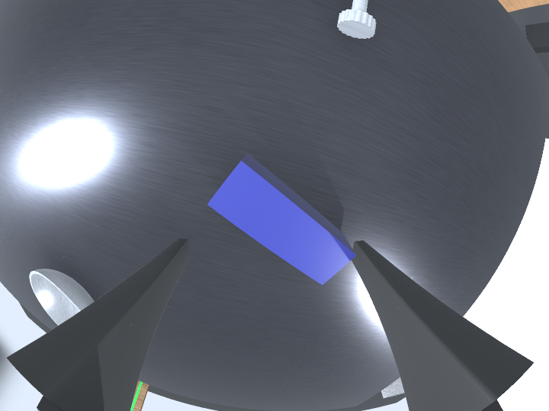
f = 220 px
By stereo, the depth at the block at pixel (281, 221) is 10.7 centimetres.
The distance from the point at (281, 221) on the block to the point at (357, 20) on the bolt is 11.4 centimetres.
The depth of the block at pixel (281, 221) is 10.7 centimetres.
